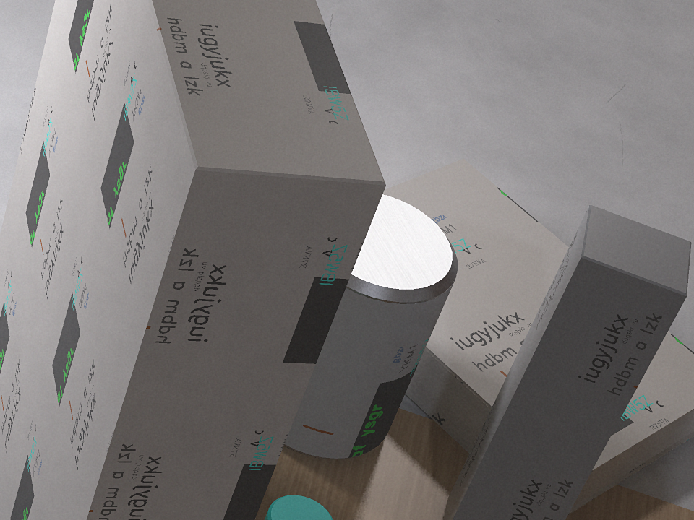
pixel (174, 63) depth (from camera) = 0.61 m.
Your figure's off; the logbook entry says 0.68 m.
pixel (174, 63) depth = 0.68 m.
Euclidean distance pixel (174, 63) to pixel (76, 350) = 0.15 m.
